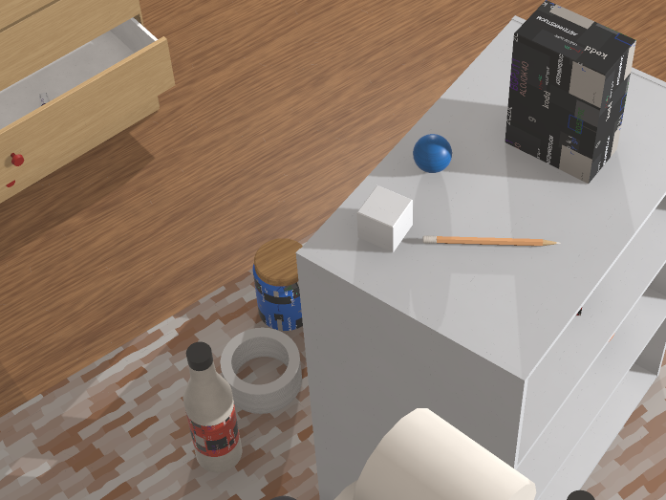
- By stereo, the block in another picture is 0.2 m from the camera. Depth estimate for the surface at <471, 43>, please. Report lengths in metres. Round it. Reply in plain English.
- It's roughly 3.5 m from the lens.
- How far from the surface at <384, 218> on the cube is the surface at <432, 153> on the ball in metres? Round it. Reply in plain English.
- Roughly 0.1 m in a straight line.
